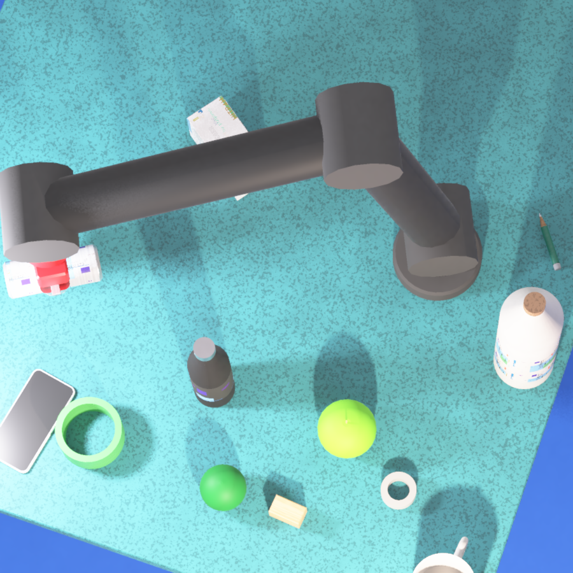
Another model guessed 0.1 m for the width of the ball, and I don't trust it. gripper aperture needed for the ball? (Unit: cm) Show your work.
Depth ≈ 384.8 cm
Opposite edges: (206, 504), (239, 471)
Span in the image = √((239 − 206)² + (504 − 471)²) = 47 px
Focal length ≈ 2720 px
Actual span = depth × span in the image / focal length = 384.8 × 47 / 2720 = 6.6 cm
